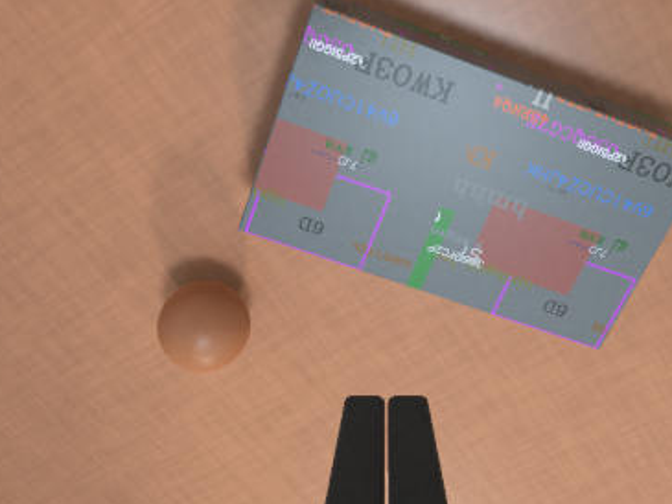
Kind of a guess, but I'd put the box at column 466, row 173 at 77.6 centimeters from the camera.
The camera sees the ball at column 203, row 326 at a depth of 38.5 centimeters.
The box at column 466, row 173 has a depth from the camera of 33.5 centimeters.
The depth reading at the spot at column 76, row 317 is 44.3 centimeters.
